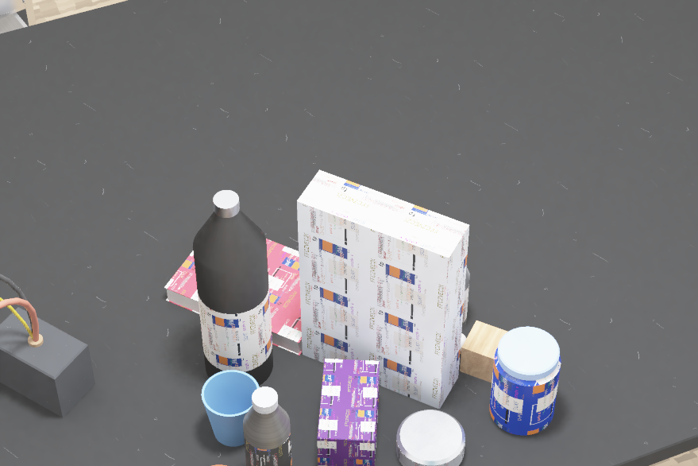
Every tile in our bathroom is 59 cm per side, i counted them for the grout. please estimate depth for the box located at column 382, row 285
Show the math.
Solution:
True span ≈ 21.1 cm
Endpoints: (300, 260), (461, 319)
Span in the image = √((461 − 300)² + (319 − 260)²) = 171 px
Focal length ≈ 1760 px
Distance = focal length × true span / span in the image = 1760 × 21.1 / 171 = 217.2 cm
